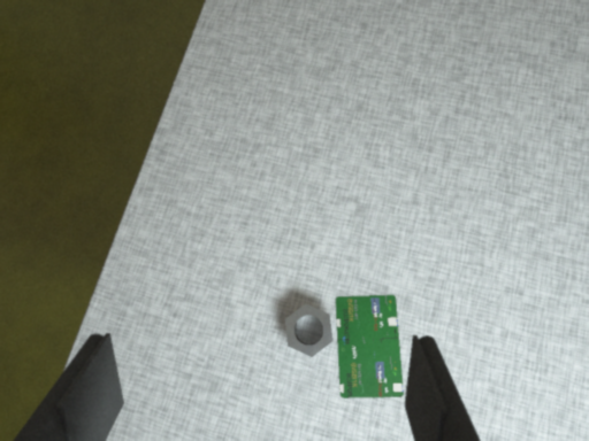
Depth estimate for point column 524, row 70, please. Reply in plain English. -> The distance from the camera to point column 524, row 70 is 42.6 cm.
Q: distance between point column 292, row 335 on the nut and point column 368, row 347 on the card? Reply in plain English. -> The vector from point column 292, row 335 on the nut to point column 368, row 347 on the card has a length of 6.9 cm.
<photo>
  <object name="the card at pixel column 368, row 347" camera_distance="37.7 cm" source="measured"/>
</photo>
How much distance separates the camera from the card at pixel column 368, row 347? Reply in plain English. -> The card at pixel column 368, row 347 sits 37.7 cm from the camera.
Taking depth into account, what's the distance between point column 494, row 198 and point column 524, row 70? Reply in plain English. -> The straight-line distance between point column 494, row 198 and point column 524, row 70 is 13.7 cm.
